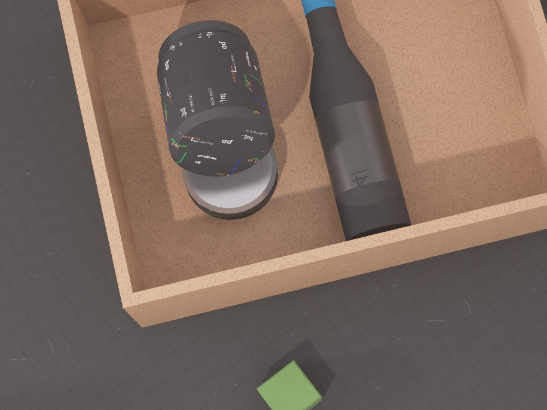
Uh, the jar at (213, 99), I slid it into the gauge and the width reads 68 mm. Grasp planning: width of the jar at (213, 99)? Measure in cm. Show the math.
Physical size ≈ 6.8 cm (given)
Answer: 6.8 cm
